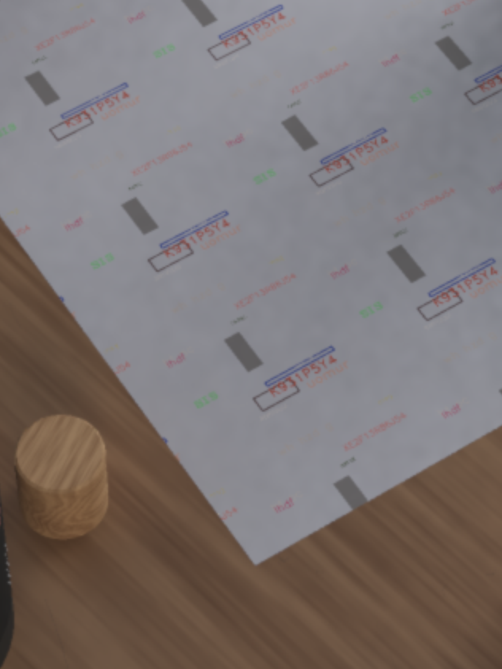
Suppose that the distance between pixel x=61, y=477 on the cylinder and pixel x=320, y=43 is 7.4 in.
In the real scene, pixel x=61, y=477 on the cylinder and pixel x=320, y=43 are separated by 7.4 in, point to point.
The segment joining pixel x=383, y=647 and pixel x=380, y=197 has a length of 5.9 in.
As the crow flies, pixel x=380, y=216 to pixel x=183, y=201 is 2.3 in.
